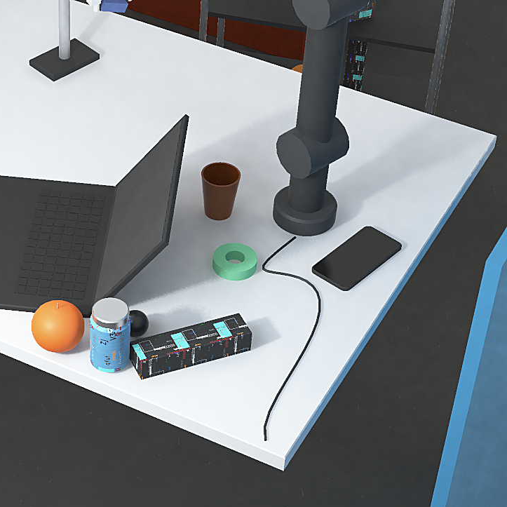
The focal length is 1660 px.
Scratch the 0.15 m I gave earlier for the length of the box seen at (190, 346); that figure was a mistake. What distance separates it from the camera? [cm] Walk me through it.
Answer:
Real span ≈ 19.0 cm
Opposite edges: (131, 361), (250, 330)
Apparent span = sqrt((250 - 131)^2 + (361 - 330)^2) = 123 px
Depth = focal length * real span / apparent span = 1660 * 19.0 / 123 = 256.4 cm
